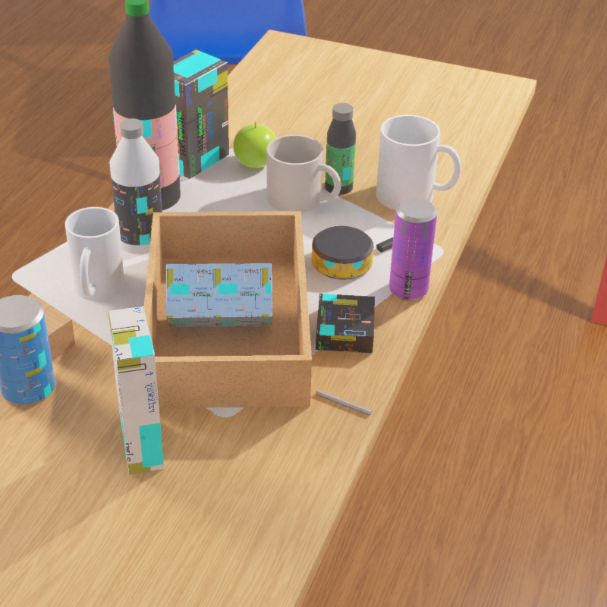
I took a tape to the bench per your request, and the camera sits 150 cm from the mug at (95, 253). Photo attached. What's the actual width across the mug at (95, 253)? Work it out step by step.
Distance from the camera ≈ 150.0 cm (given)
Edges: (70, 257), (120, 250)
Size in the image = √((120 - 70)² + (257 - 250)²) = 50 px
Focal length ≈ 1140 px
Physical size = distance from the camera × size in the image / focal length = 150.0 × 50 / 1140 = 6.6 cm
